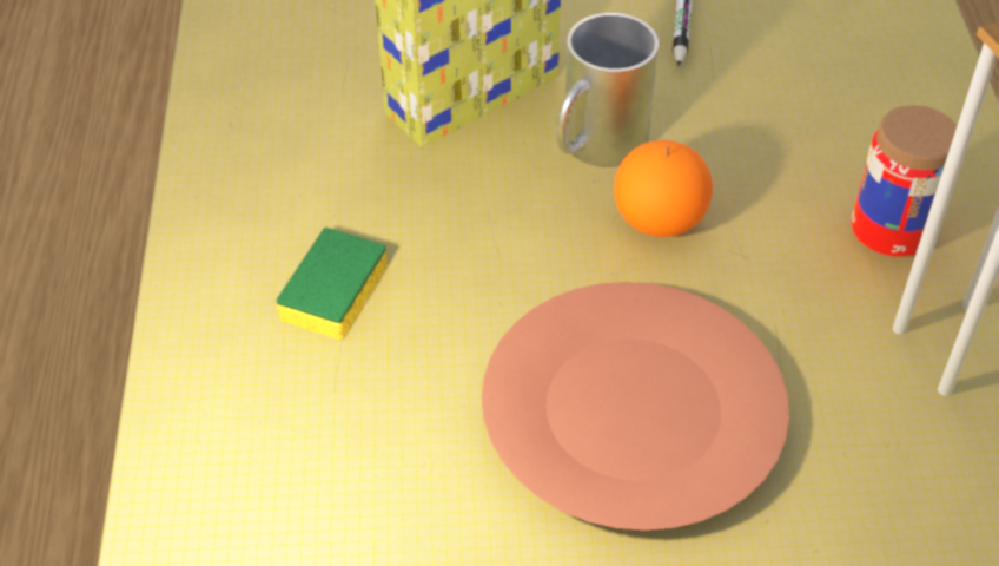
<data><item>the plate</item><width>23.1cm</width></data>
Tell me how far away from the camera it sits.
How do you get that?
Actual size = 23.1 cm (as stated)
Opposite edges: (482, 391), (789, 419)
Size in the image = sqrt((789 - 482)^2 + (419 - 391)^2) = 308 px
Focal length: about 1430 px
Distance = focal length * actual size / size in the image = 1430 * 23.1 / 308 = 107.2 cm
